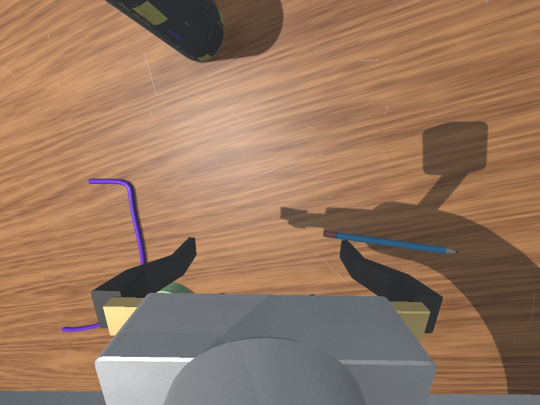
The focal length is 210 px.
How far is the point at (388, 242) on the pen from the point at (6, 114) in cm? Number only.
48.7

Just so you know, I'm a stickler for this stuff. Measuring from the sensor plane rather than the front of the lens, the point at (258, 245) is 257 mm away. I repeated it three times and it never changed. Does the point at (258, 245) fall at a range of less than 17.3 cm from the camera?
no

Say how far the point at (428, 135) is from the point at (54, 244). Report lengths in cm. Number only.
49.7

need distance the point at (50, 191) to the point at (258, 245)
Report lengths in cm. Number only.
29.7

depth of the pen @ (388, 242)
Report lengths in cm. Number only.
22.2

